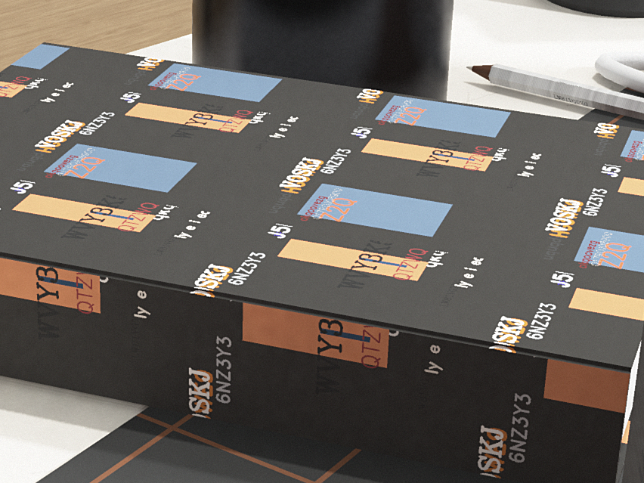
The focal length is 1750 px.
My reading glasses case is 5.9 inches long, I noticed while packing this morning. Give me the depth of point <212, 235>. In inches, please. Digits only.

16.3

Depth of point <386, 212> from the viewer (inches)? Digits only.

17

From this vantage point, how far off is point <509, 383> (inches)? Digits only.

14.7

